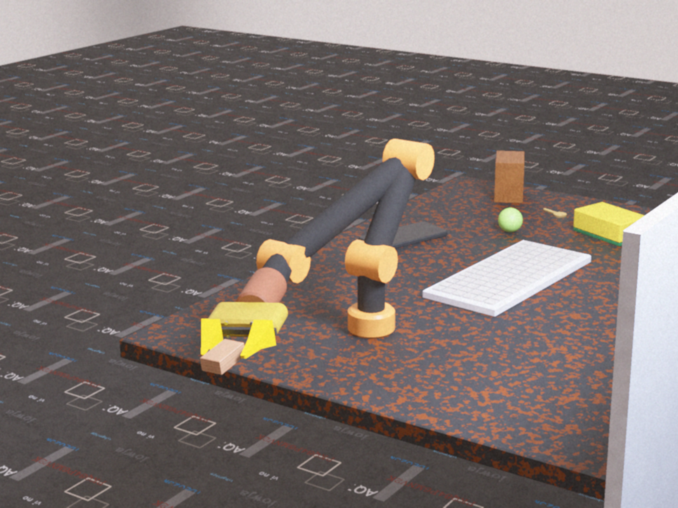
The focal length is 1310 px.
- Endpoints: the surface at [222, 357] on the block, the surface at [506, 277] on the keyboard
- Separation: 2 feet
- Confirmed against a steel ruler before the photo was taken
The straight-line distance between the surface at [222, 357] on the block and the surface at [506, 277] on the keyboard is 2 feet.
